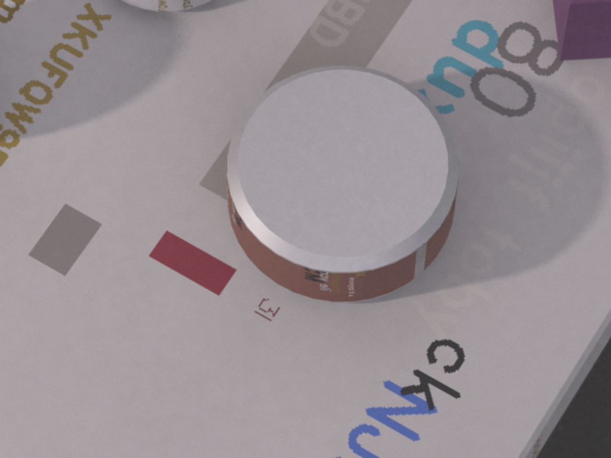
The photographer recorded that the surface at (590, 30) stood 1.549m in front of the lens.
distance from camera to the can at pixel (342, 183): 1.491m
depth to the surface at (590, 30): 1.549m
